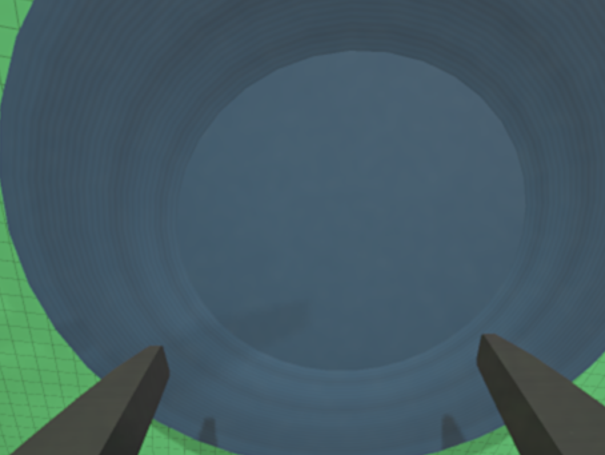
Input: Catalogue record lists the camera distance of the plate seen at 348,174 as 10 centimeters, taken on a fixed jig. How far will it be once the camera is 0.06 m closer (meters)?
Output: 0.04
